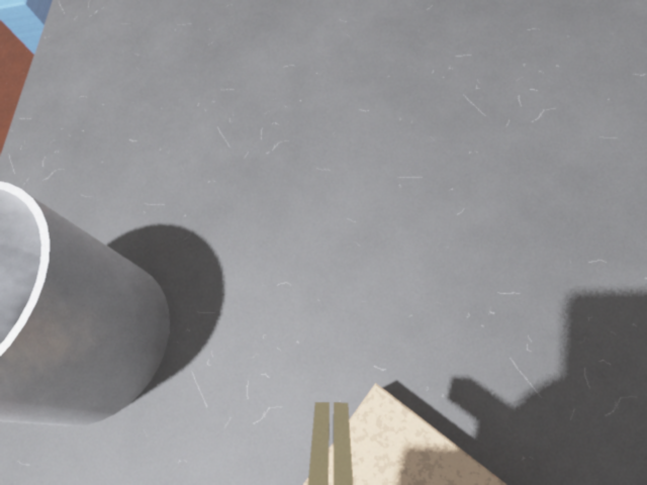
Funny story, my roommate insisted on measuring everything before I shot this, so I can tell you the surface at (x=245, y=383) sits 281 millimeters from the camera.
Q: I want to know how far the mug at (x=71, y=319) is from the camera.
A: Around 218 millimeters.
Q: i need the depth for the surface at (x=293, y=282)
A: Around 302 millimeters.
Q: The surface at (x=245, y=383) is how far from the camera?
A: 281 millimeters.
